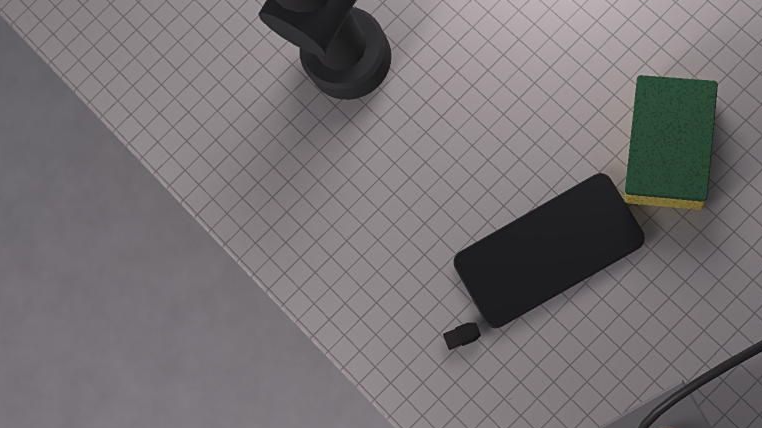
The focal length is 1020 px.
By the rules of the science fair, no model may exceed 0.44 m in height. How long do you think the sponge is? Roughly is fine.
0.11 m
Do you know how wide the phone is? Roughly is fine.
0.08 m
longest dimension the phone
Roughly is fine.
0.16 m
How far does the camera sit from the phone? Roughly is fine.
0.89 m
